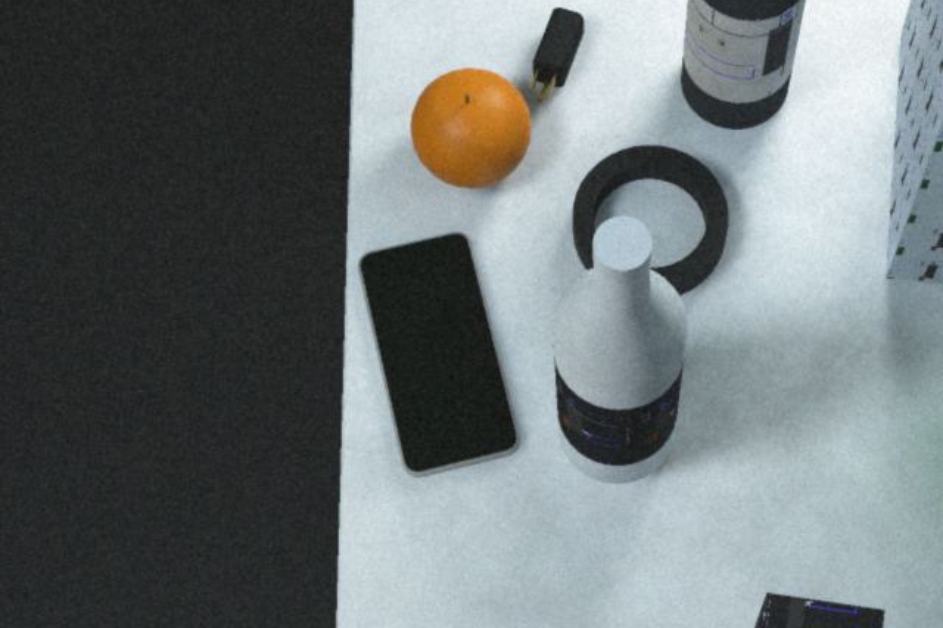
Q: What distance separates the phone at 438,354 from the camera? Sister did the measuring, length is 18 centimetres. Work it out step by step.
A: Physical span ~ 18.0 cm (your figure)
Opposite edges: (408, 241), (464, 466)
Span in the image = sqrt((464 - 408)**2 + (466 - 241)**2) = 232 px
Focal length ~ 1930 px
Distance from the camera = focal length * physical span / span in the image = 1930 * 18.0 / 232 = 149.7 cm
